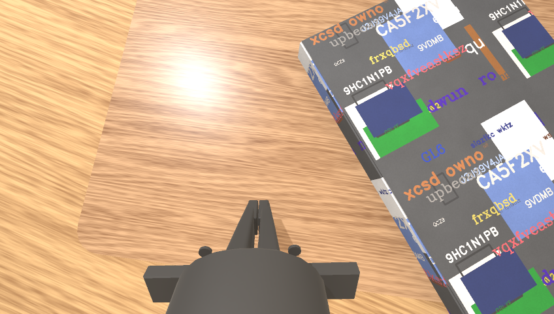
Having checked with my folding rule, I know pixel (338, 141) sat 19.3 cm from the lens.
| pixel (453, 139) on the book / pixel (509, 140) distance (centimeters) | 3.8 |
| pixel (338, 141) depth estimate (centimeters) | 19.3 |
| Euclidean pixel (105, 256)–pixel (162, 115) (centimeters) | 11 |
